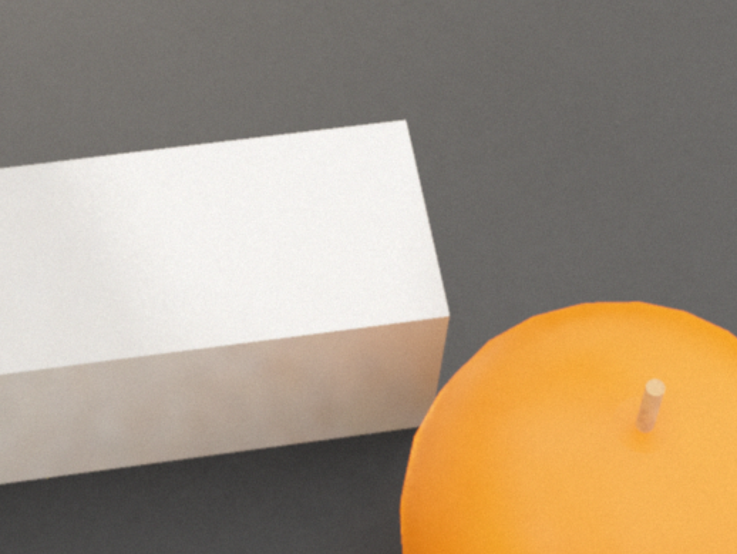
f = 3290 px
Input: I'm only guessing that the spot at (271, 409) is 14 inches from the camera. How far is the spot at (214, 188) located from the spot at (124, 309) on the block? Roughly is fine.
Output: It's about 1 inch.
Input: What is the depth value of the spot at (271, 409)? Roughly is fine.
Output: Approximately 19 inches.
